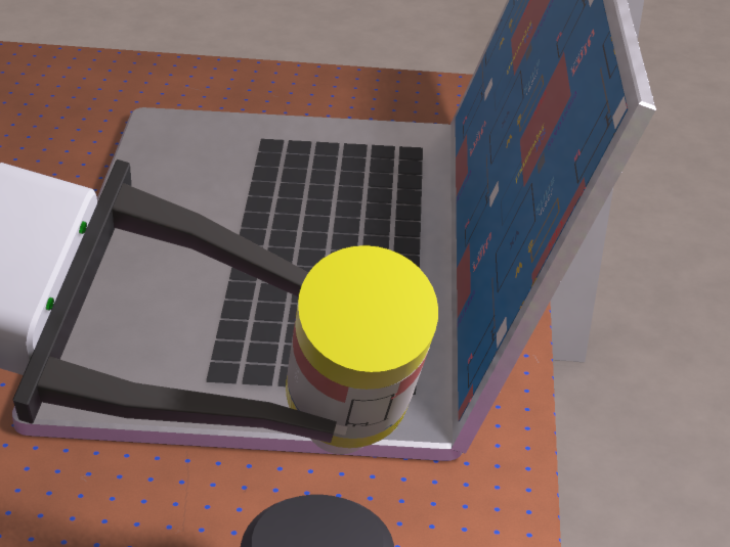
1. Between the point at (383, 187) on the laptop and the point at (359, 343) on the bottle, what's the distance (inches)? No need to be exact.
17
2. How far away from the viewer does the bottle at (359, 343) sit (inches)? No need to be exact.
19
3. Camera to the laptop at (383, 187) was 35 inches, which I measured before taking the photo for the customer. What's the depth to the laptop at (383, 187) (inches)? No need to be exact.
35
